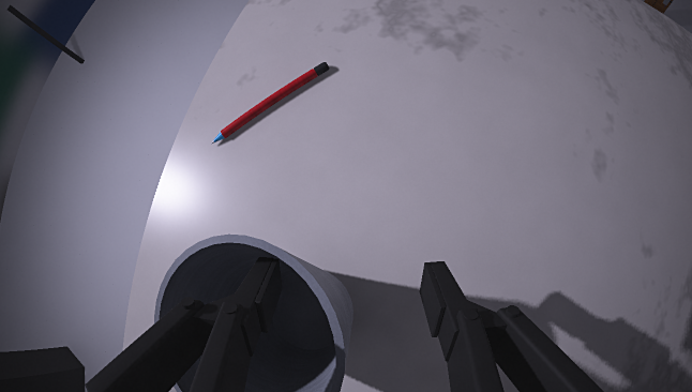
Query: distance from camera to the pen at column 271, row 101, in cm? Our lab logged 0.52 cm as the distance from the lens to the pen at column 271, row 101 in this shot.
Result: I think there's been a mix-up: it looks like 21.6 cm, not 0.52 cm.
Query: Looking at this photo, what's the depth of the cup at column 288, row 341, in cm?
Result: about 17.6 cm
